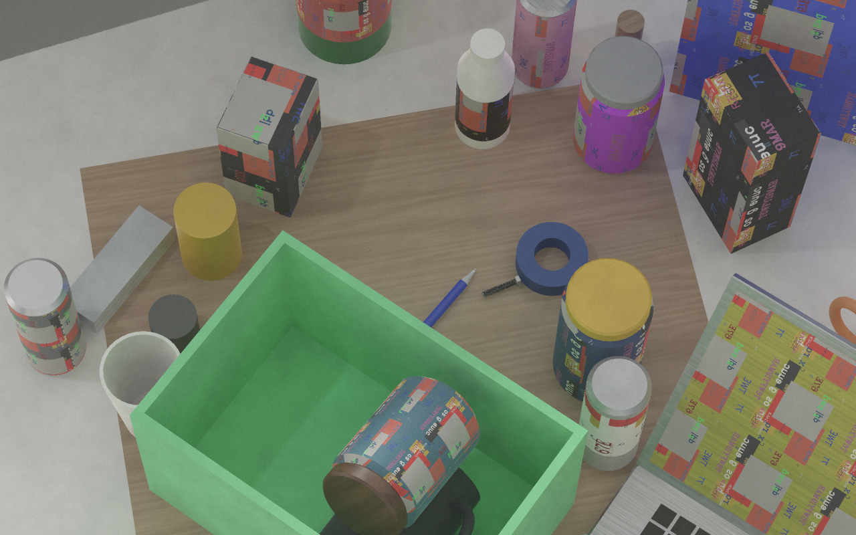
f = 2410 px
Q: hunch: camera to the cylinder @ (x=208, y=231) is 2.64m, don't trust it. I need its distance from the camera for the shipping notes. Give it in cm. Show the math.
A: True span ≈ 5.3 cm
Edge pixels: (177, 236), (238, 227)
Span in the image = √((238 - 177)² + (236 - 227)²) = 62 px
Distance from the camera = focal length × true span / span in the image = 2410 × 5.3 / 62 = 206.0 cm
